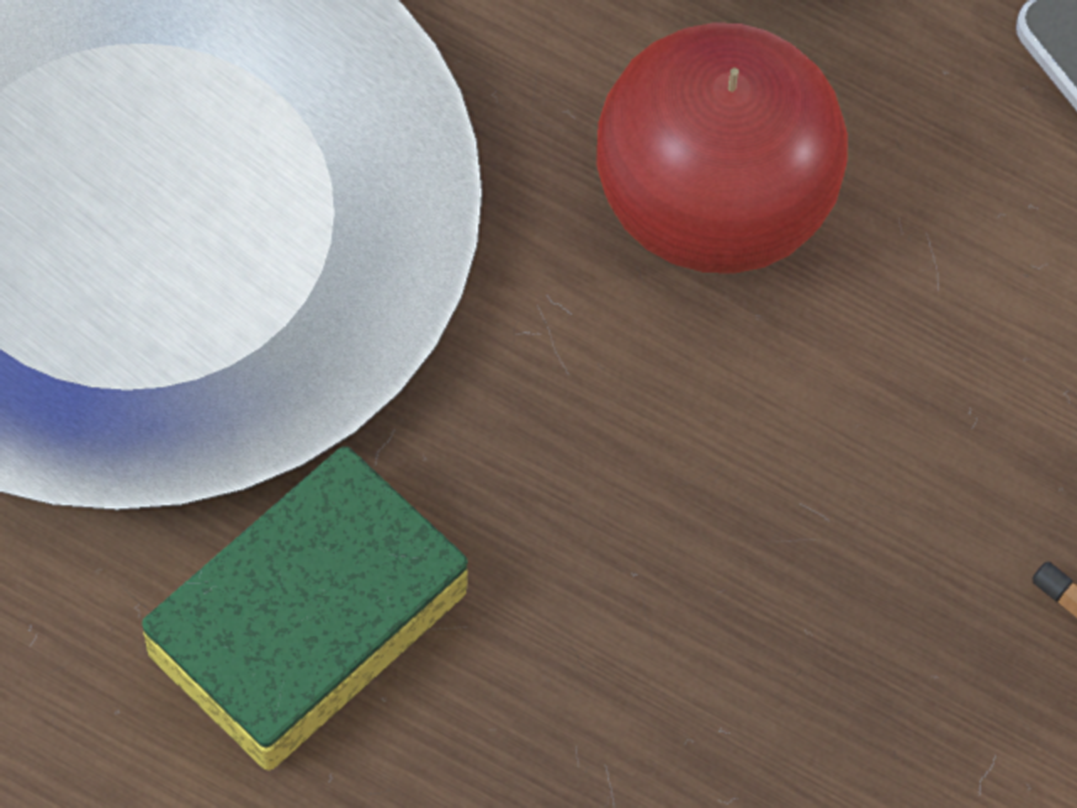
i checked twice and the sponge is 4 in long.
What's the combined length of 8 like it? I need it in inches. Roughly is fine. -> That would be 32 in.
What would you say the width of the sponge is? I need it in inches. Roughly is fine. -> 3 in
